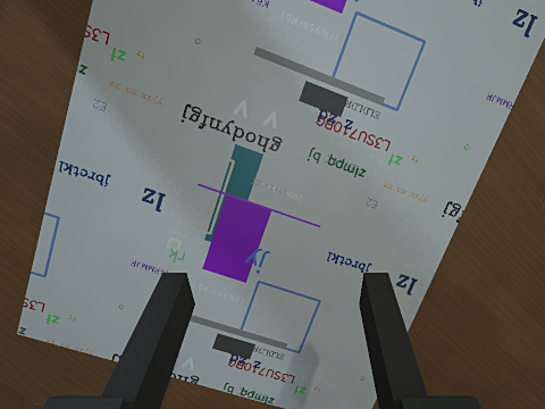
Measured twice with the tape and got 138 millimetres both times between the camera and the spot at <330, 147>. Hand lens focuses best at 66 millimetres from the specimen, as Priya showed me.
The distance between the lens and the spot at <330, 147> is 138 millimetres.
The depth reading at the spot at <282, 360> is 159 millimetres.
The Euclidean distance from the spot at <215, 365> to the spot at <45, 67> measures 152 millimetres.
